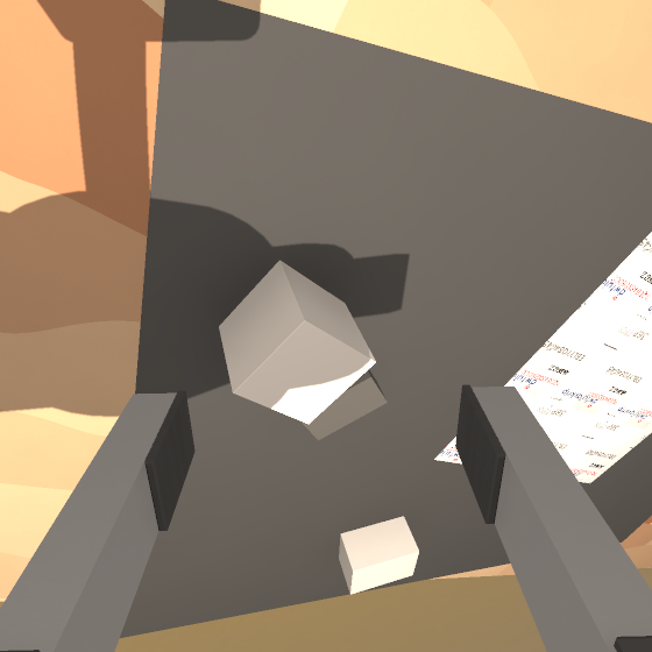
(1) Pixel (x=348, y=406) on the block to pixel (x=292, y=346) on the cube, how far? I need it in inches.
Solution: Roughly 3.4 inches.
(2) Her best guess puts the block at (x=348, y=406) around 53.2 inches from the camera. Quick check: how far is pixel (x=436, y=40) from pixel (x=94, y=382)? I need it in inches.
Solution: They're about 7.9 inches apart.
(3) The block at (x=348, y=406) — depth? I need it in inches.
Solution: Maybe 10.7 inches.
